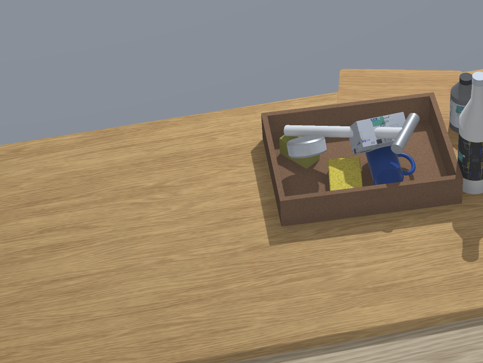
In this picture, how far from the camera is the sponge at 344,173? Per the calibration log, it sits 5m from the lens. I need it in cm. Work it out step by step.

Depth = 500.0 cm (your figure)
No estimate is needed, so the answer is 500.0 cm.
